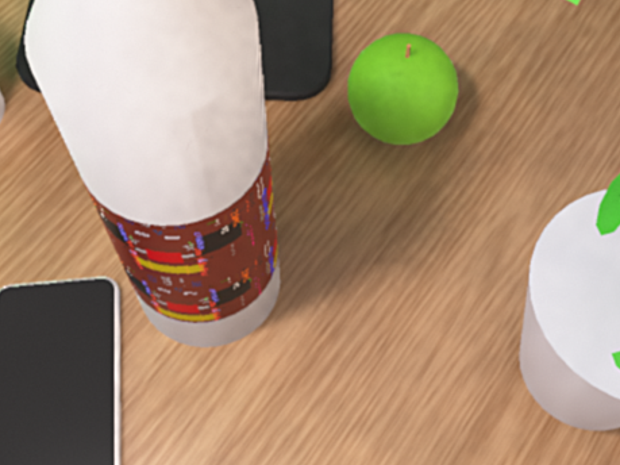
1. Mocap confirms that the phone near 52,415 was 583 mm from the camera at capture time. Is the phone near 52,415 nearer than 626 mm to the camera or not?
Yes.
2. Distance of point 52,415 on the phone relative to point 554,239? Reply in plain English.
A straight line from point 52,415 on the phone to point 554,239 would be 349 mm long.
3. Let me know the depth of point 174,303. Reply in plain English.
Point 174,303 is at a depth of 547 mm.
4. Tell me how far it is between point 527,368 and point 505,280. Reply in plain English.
Measured in 3D, the distance from point 527,368 to point 505,280 is 86 mm.
